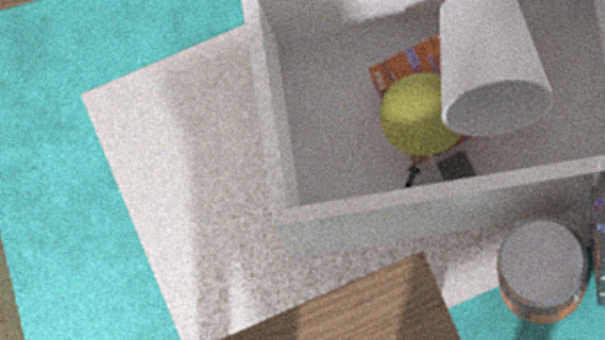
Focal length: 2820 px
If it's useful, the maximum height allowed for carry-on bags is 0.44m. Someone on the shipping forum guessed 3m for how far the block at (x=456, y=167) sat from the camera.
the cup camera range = 2.23m
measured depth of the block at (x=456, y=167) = 2.38m
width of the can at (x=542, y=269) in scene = 0.07m
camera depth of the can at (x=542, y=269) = 2.27m
